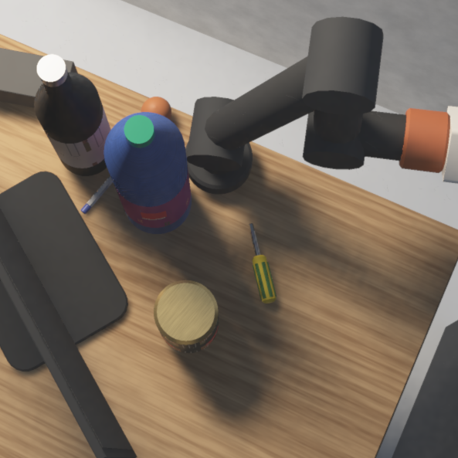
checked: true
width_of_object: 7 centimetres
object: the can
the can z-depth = 116 centimetres
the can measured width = 7 centimetres
